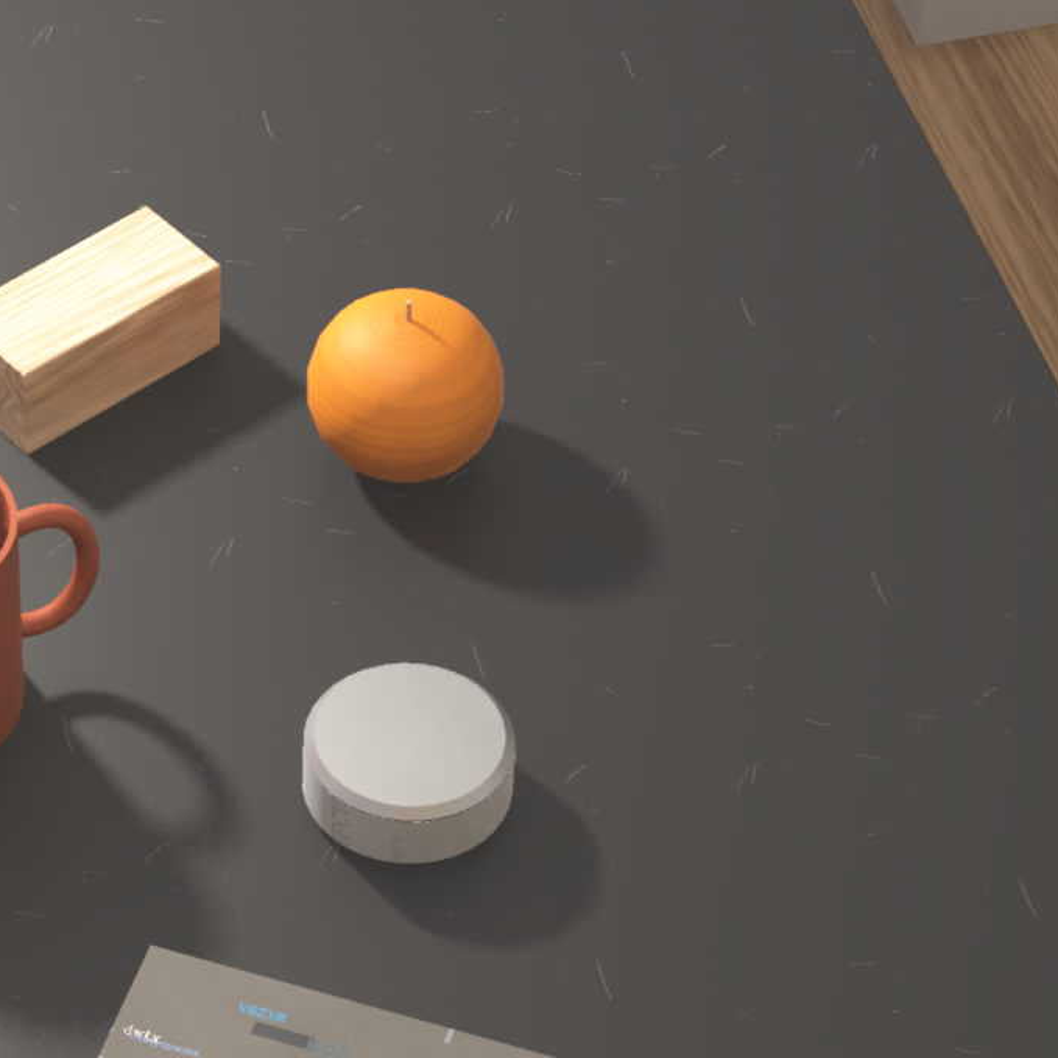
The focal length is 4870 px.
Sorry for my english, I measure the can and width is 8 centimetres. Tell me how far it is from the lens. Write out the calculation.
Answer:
Physical span = 8.0 cm (from the question)
Edge pixels: (303, 764), (513, 764)
Span in the image = 513 - 303 = 210 px
Distance = focal length × physical span / span in the image = 4870 × 8.0 / 210 = 185.5 cm
